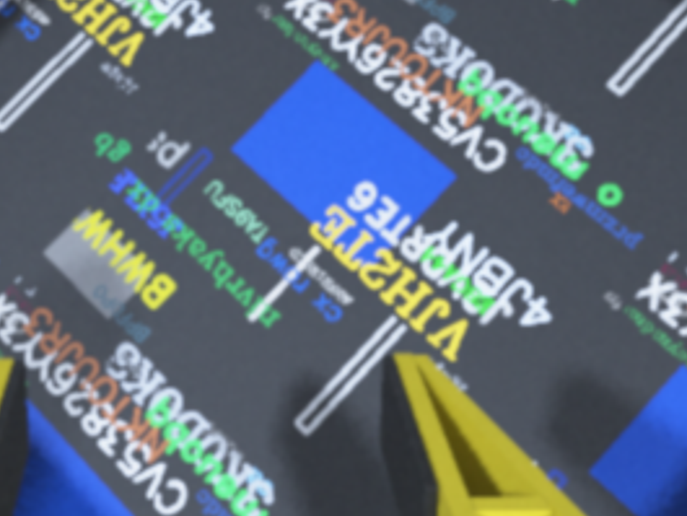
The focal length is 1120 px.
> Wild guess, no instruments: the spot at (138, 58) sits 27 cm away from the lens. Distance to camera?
19.8 cm.
